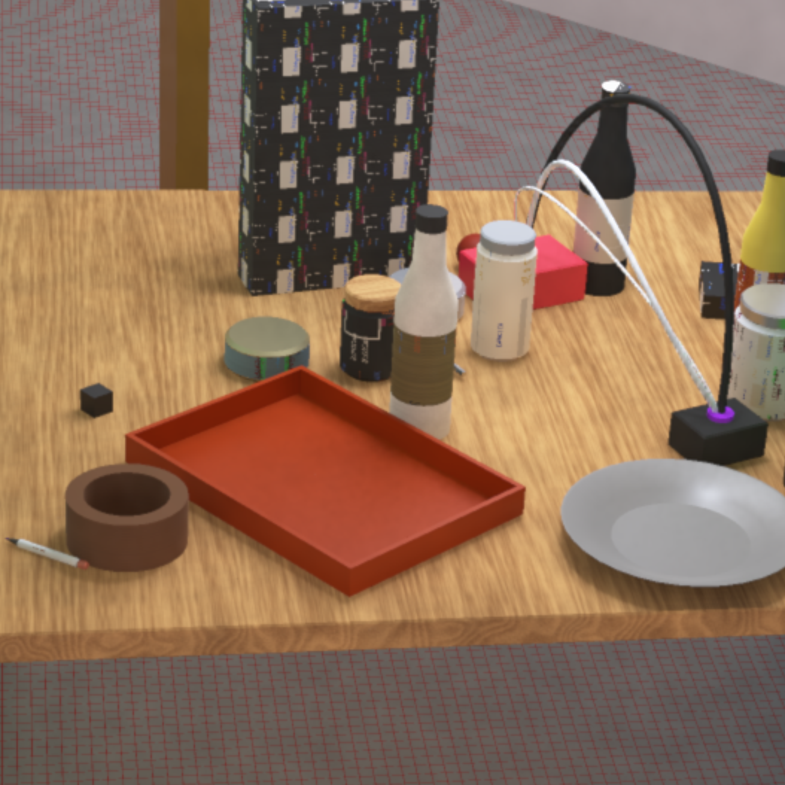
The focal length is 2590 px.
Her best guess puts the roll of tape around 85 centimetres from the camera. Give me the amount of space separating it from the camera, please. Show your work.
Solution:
True size ~ 10.4 cm
Opposite edges: (66, 517), (186, 517)
Apparent size = 186 - 66 = 120 px
Depth = focal length * true size / apparent size = 2590 * 10.4 / 120 = 224.5 cm
